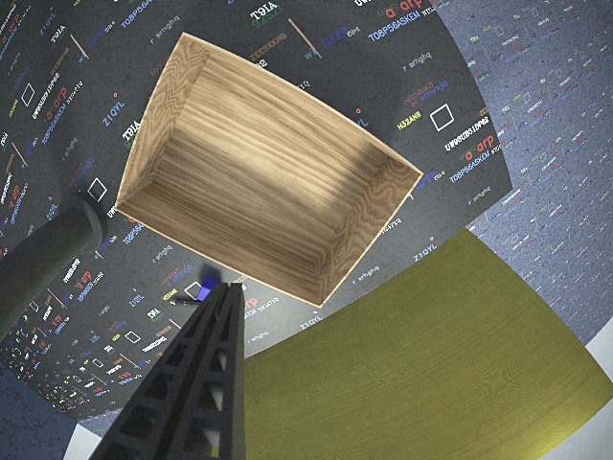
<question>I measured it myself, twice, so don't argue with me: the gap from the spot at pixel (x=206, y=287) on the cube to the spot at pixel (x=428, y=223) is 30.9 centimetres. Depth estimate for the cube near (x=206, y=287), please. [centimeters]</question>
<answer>Depth: 33.6 centimetres.</answer>
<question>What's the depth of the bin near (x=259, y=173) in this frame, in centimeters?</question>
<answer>29.7 centimetres from the camera.</answer>
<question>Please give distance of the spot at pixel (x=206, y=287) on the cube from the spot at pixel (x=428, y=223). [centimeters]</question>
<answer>I'll go with the given 30.9 centimetres.</answer>
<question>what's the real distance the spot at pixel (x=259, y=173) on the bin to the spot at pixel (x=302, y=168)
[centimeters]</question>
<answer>Straight line: 4.9 centimetres.</answer>
